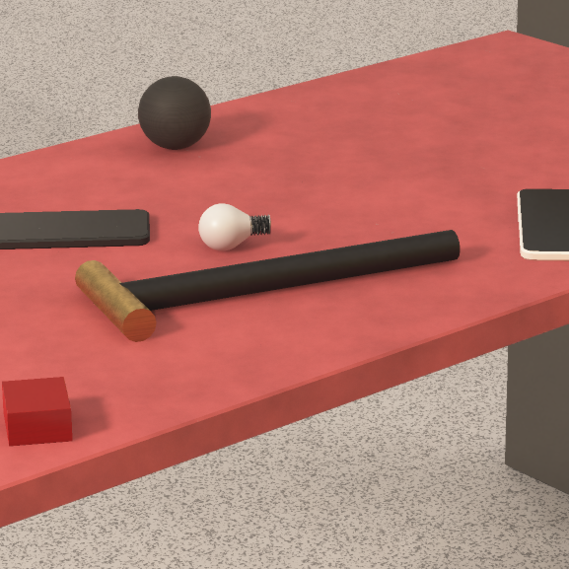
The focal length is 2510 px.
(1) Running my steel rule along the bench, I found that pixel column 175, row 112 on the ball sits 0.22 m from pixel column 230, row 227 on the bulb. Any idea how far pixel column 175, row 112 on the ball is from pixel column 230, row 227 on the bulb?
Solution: 0.22 m
